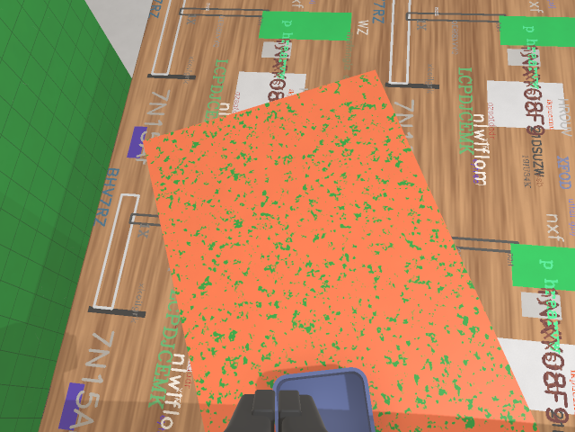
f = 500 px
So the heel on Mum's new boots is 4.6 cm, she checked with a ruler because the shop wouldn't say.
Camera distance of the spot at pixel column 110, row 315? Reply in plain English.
About 50.5 cm.

